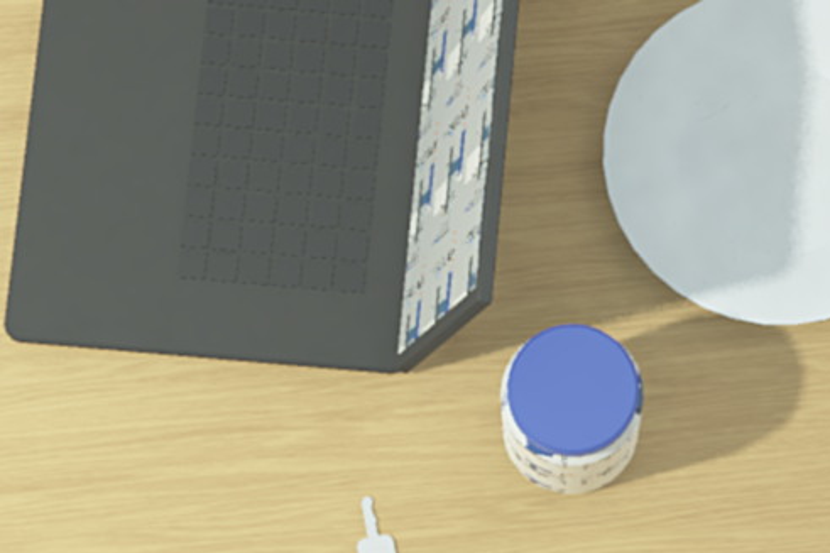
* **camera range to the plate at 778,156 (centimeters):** 192
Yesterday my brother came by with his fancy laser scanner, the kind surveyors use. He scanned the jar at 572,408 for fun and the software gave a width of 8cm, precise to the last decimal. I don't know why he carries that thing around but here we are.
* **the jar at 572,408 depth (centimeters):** 183
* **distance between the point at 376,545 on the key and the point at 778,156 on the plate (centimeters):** 35
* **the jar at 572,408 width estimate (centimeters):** 8
